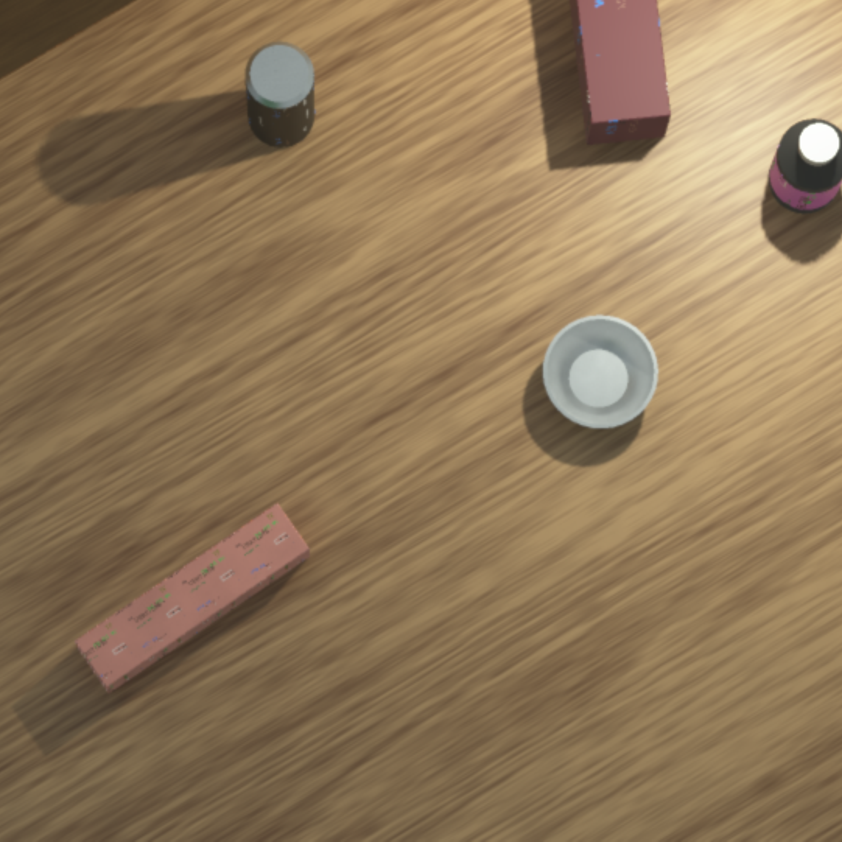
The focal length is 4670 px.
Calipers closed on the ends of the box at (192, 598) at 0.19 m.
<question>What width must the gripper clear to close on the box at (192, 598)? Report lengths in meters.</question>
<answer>0.05</answer>
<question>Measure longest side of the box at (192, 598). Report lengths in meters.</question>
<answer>0.19</answer>
